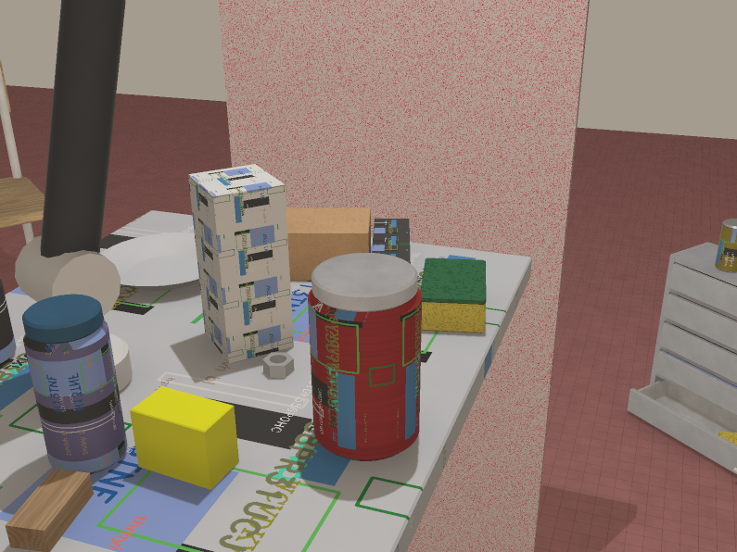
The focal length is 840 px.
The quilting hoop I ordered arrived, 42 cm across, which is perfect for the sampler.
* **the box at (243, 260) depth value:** 78 cm.
